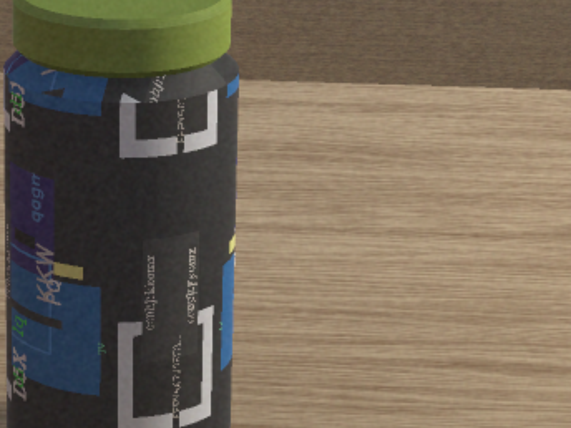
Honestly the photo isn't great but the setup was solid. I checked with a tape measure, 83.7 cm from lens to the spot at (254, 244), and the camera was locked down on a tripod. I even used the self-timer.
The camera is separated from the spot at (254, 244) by 83.7 cm.
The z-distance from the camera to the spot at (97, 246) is 63 cm.
